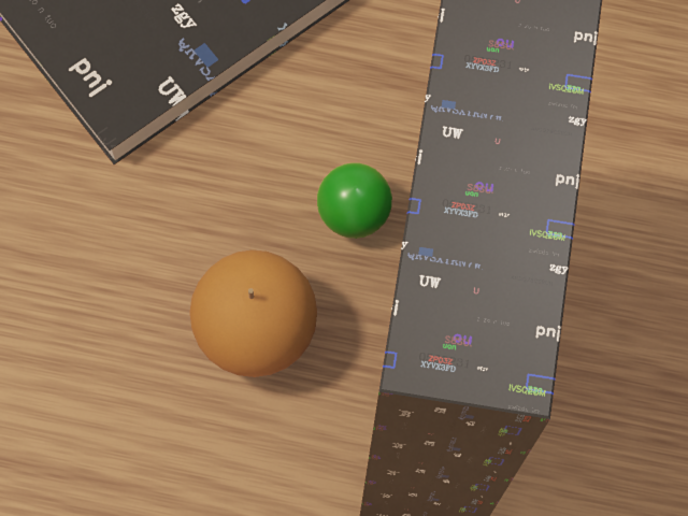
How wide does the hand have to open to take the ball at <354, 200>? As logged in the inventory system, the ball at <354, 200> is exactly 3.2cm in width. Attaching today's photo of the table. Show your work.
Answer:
Physical span ≈ 3.2 cm, as given
Answer: 3.2 cm
